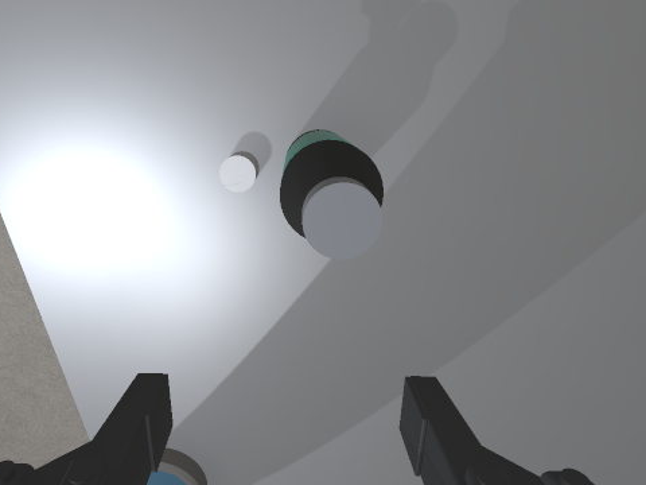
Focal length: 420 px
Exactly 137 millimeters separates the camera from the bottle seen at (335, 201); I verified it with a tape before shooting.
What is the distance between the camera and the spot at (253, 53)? Roughly 252 millimeters
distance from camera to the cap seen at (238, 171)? Roughly 247 millimeters
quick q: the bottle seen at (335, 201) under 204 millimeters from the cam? Yes
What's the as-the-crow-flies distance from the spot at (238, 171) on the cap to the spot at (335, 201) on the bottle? Roughly 127 millimeters
